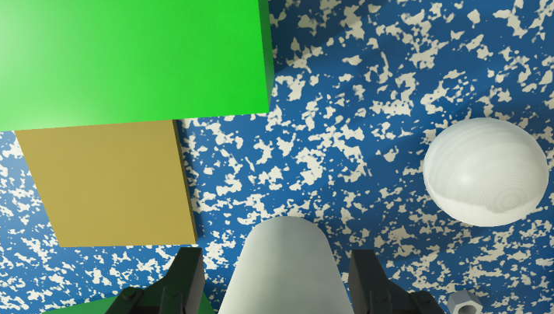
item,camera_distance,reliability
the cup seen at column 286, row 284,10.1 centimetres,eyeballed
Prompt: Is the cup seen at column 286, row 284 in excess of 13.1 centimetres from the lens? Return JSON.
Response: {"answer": true}

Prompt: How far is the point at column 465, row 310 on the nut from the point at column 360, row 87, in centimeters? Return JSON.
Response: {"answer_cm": 19.1}

